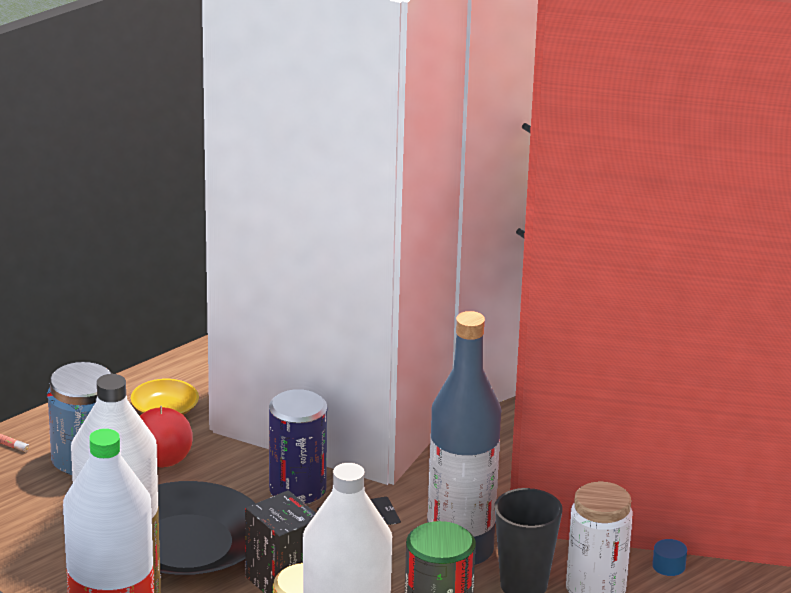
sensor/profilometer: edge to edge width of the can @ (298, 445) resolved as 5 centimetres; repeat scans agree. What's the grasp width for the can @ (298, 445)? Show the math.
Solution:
Actual span = 5.0 cm (from the question)
So the width is 5.0 cm.
